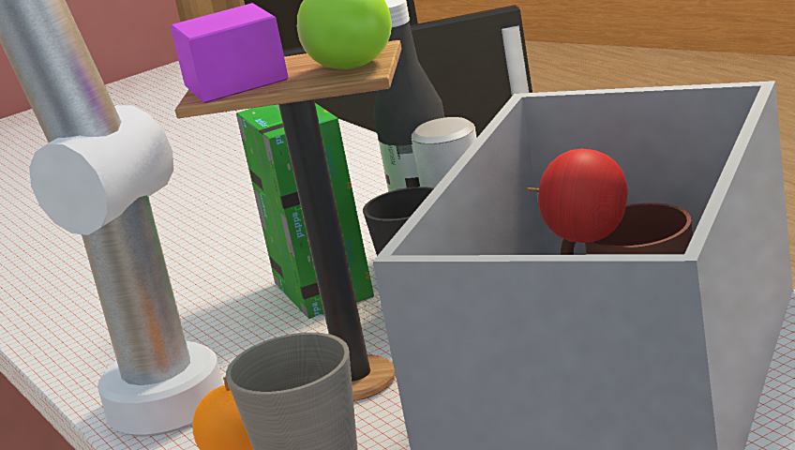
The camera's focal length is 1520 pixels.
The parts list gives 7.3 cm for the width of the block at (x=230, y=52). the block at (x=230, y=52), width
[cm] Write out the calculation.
True span = 7.3 cm (from the question)
Answer: 7.3 cm
